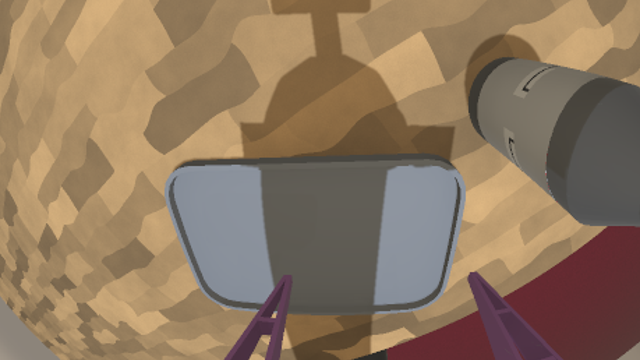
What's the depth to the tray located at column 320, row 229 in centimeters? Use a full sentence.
Seen from the camera, the tray located at column 320, row 229 lies at a depth of 21.5 centimetres.
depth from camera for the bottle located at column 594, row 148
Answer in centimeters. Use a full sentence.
The range from the camera to the bottle located at column 594, row 148 is 6.6 centimetres.
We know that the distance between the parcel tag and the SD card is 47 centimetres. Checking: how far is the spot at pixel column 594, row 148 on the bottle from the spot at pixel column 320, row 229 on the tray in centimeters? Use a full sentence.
The direct distance between the spot at pixel column 594, row 148 on the bottle and the spot at pixel column 320, row 229 on the tray works out to 18 centimetres.
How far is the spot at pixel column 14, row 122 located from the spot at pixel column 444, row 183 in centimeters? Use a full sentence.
A string stretched from the spot at pixel column 14, row 122 to the spot at pixel column 444, row 183 would measure 44.6 centimetres.
